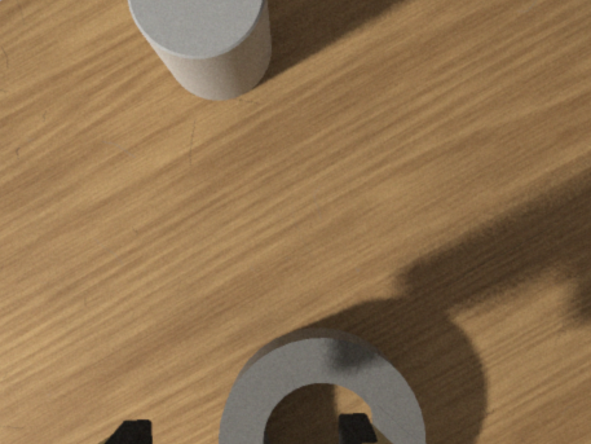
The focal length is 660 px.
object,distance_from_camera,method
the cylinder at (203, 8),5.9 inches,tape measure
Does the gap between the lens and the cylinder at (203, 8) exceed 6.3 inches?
No.
